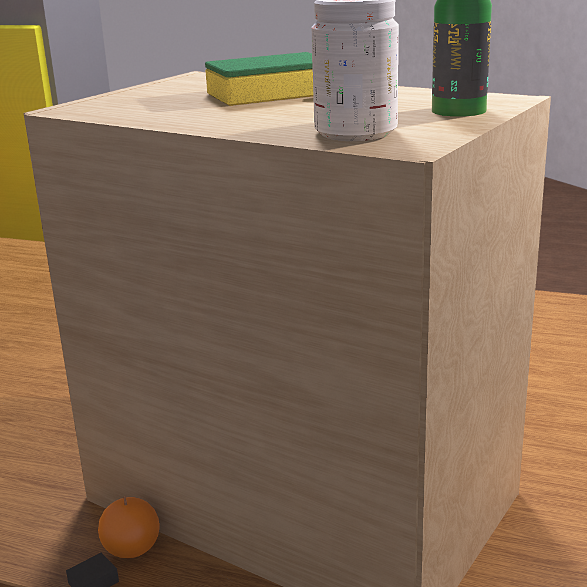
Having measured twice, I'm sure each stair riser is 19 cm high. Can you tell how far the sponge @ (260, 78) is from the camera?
81.3 cm.

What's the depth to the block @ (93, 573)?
85.2 cm.

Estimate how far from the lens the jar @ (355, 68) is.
63.7 cm.

